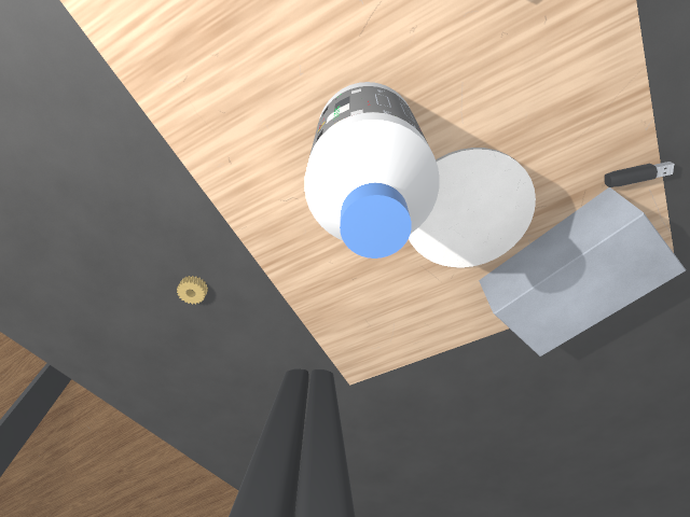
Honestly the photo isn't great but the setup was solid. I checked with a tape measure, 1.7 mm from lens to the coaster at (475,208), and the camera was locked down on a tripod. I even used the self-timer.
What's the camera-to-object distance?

1.7 mm can't be right. It looks like about 324 mm.

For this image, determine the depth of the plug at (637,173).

~300 mm

